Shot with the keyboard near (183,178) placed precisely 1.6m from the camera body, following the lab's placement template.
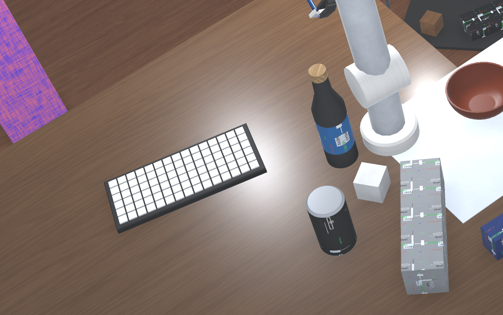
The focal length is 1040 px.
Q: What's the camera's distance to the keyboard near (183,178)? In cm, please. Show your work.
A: Distance from the camera = 160.0 cm (your figure)
There's nothing to calculate: the depth is 160.0 cm.
